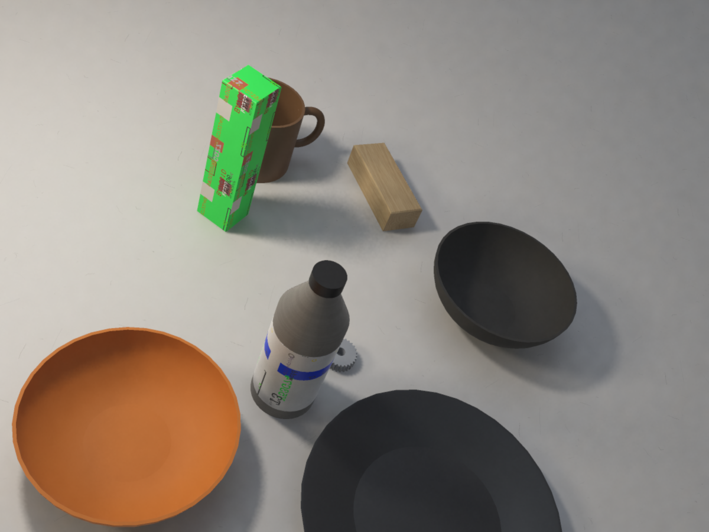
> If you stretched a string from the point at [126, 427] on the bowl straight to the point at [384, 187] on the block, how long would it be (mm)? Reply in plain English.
The segment joining the point at [126, 427] on the bowl and the point at [384, 187] on the block has a length of 424 millimetres.
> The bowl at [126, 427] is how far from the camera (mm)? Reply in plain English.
The z-distance from the camera to the bowl at [126, 427] is 733 millimetres.
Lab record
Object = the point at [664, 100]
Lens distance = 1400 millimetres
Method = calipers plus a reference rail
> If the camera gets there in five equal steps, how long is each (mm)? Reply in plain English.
Going by the figure you gave, it's 280 millimetres.
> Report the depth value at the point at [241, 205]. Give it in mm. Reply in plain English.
In camera coordinates, the point at [241, 205] has a depth of 930 millimetres.
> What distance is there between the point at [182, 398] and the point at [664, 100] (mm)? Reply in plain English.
Going straight from the point at [182, 398] to the point at [664, 100] covers 1021 millimetres.
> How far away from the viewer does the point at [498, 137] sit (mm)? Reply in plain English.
The camera sees the point at [498, 137] at a depth of 1200 millimetres.
